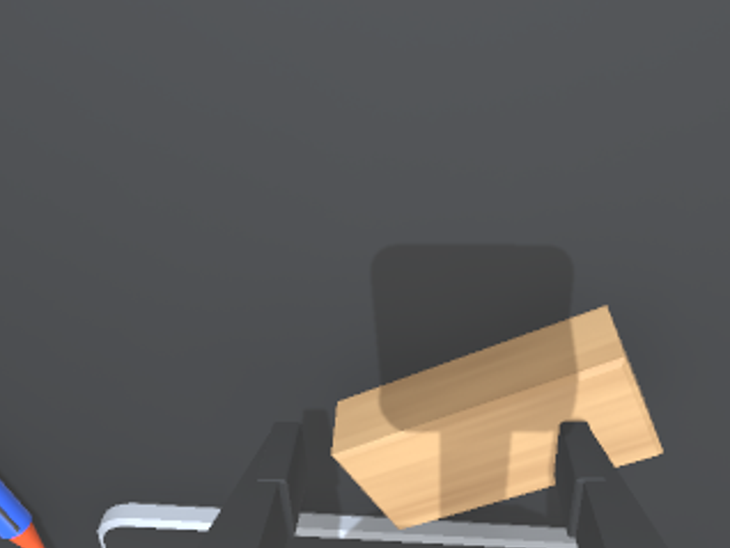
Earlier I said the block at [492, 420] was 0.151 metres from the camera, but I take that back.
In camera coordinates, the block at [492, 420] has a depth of 0.149 metres.
